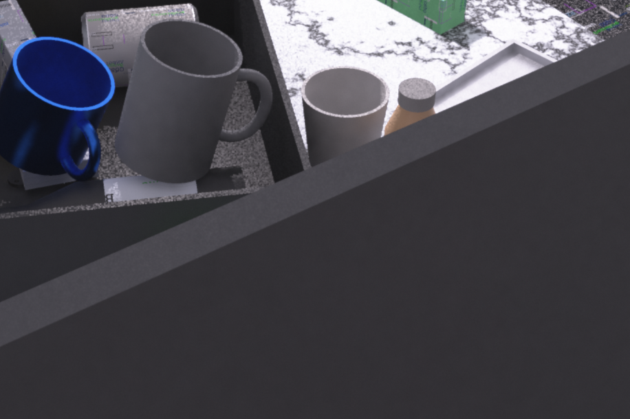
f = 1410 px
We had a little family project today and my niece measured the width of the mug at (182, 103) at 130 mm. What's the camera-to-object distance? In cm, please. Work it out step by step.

True size ~ 13.0 cm (from the question)
Edge pixels: (128, 89), (264, 122)
Size in pixels = sqrt((264 - 128)**2 + (122 - 89)**2) = 140 px
Depth = focal length * true size / size in pixels = 1410 * 13.0 / 140 = 130.9 cm
